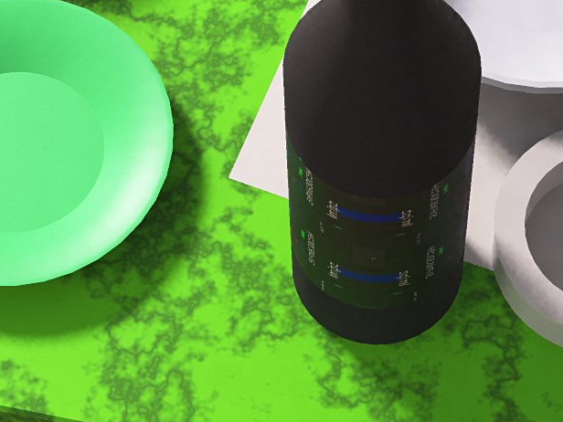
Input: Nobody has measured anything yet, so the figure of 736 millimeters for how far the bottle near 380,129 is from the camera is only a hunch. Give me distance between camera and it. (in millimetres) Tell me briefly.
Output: Estimated at 980 millimeters.
